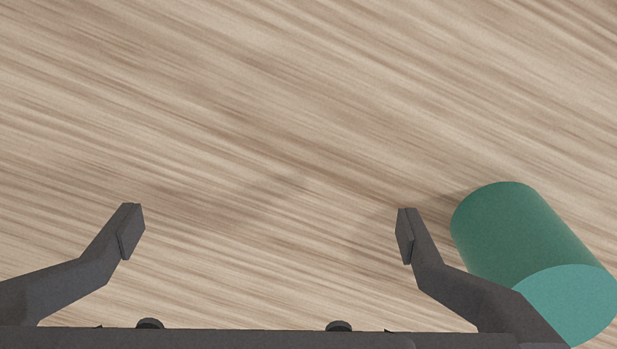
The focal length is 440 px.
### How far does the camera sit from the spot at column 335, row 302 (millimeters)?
209 millimetres.

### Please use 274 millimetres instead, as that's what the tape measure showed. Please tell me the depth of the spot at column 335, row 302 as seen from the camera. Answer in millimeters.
274 millimetres.

